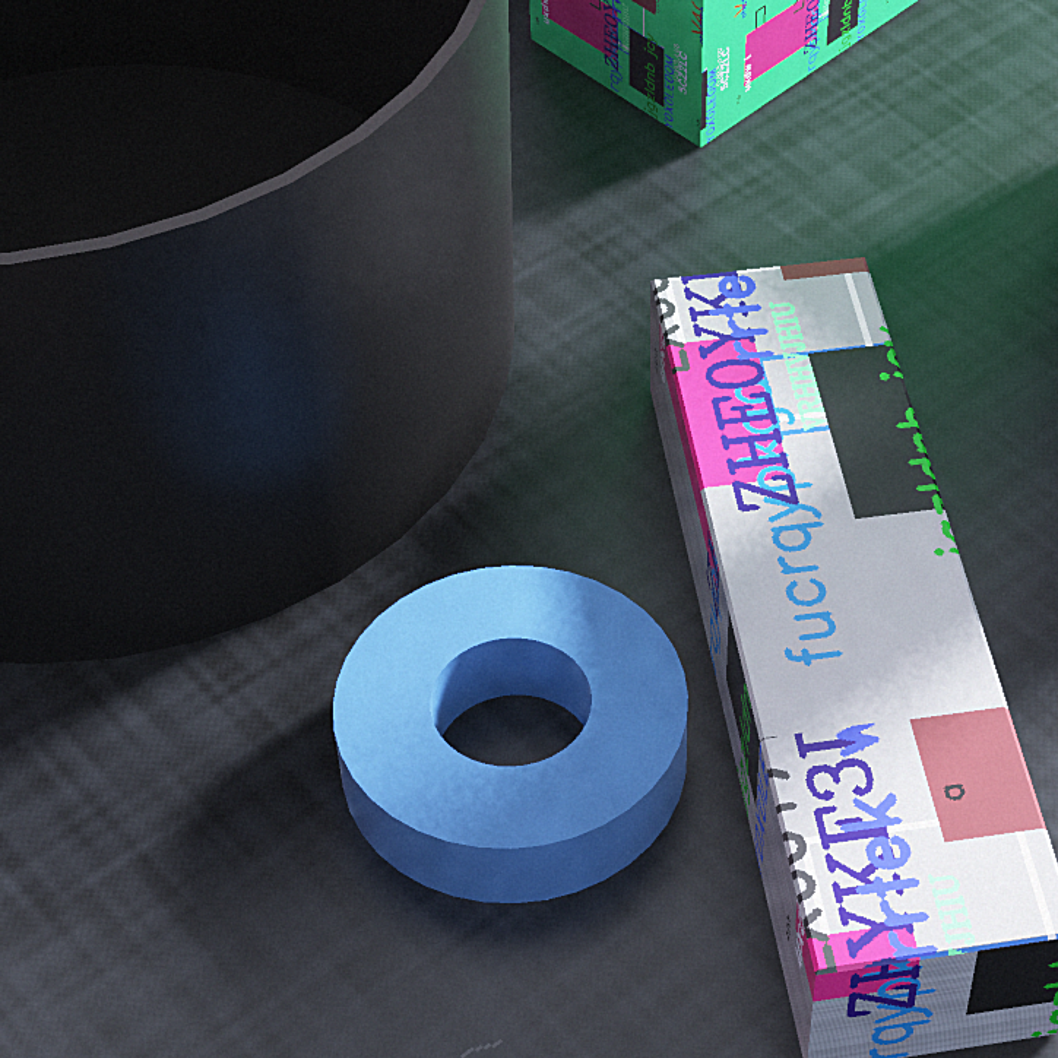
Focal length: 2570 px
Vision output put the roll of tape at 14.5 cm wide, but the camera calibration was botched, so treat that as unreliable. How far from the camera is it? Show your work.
Physical span: about 6.9 cm
Endpoints: (335, 734), (686, 734)
Apparent span = 686 - 335 = 351 px
Distance = focal length * physical span / apparent span = 2570 * 6.9 / 351 = 50.5 cm
